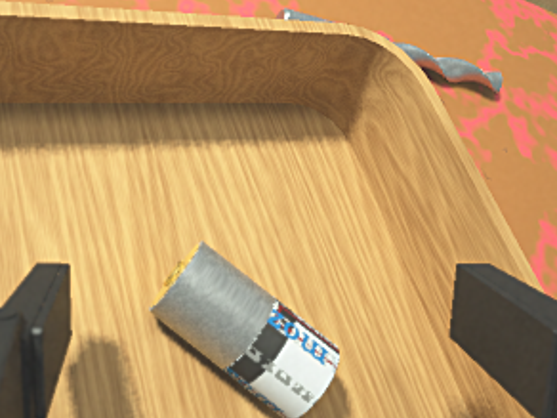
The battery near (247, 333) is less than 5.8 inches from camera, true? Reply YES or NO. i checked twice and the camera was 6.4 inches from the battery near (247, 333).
NO
